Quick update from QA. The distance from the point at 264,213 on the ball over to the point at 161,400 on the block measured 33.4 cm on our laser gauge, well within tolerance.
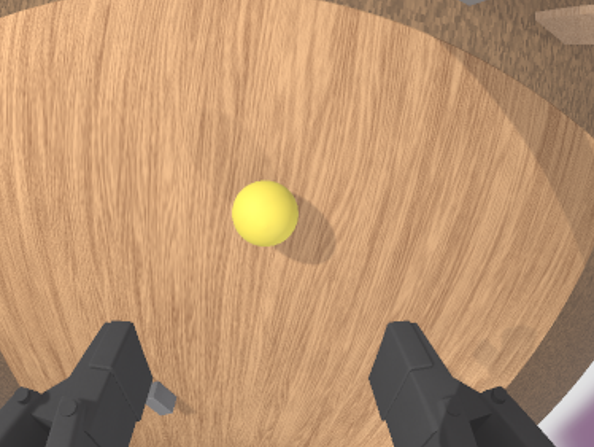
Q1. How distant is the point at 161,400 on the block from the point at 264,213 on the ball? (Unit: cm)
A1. 33.4 cm.

